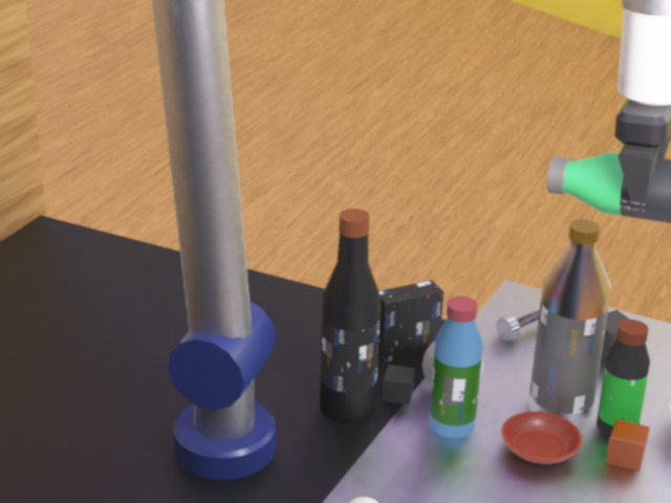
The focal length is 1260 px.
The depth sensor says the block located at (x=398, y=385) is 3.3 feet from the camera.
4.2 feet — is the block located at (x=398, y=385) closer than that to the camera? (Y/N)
Y.

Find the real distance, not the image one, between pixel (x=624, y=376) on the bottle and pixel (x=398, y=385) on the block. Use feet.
0.6 feet.

